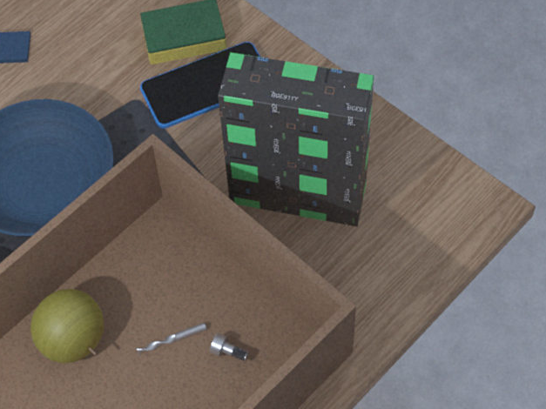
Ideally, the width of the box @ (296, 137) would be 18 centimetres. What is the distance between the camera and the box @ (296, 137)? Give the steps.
True size ≈ 15.7 cm
Edges: (221, 128), (368, 151)
Size in the image = √((368 - 221)² + (151 - 128)²) = 149 px
Focal length ≈ 1220 px
Distance from the camera = focal length · true size / size in the image = 1220 · 15.7 / 149 = 128.6 cm
